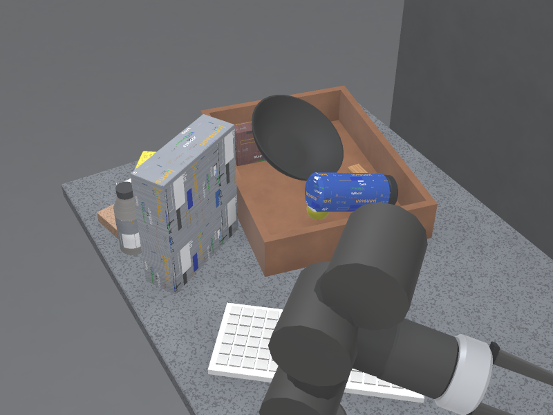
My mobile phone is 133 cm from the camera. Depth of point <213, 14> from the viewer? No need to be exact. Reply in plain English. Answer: 358 cm or so.
